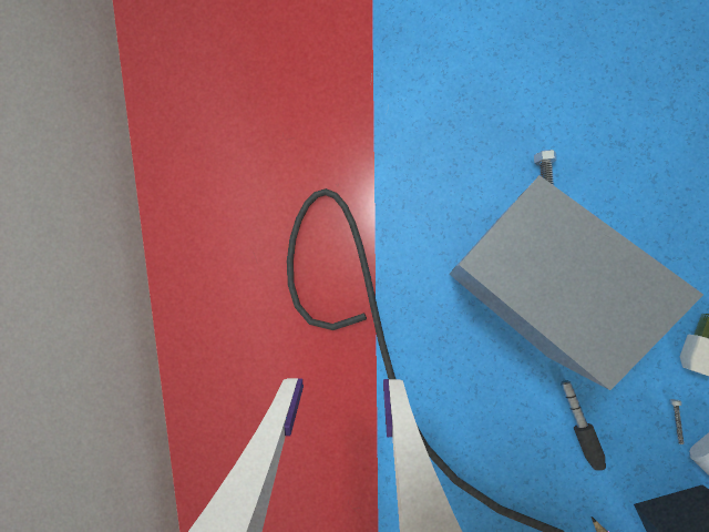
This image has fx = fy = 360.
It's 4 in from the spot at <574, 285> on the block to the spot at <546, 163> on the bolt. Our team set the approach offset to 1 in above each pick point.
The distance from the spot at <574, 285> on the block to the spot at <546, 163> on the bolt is 4 in.
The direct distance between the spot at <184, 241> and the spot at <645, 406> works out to 13 in.
